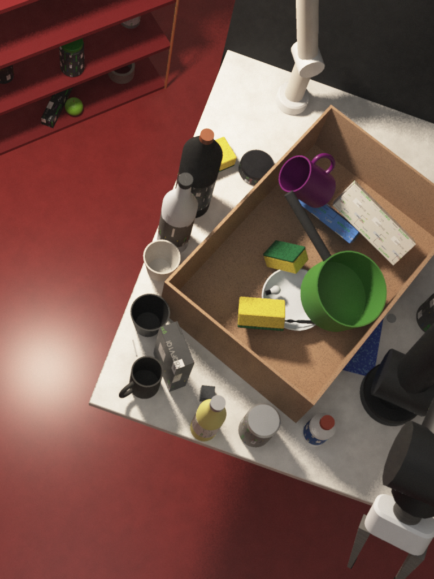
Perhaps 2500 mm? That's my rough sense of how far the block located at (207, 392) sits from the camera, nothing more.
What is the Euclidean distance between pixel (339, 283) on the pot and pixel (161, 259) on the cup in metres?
Approximately 0.41 m

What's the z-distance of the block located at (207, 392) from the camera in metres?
Approximately 1.91 m

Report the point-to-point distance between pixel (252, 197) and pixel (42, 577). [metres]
Approximately 1.33 m

